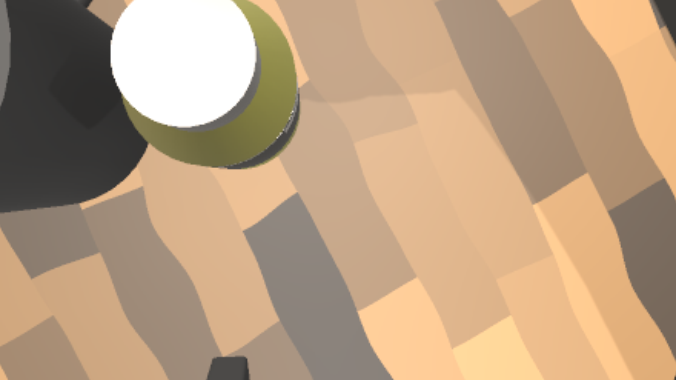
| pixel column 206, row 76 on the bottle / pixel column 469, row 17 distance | 0.129 m |
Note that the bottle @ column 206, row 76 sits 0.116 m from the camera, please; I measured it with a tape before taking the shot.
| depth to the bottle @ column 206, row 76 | 0.116 m |
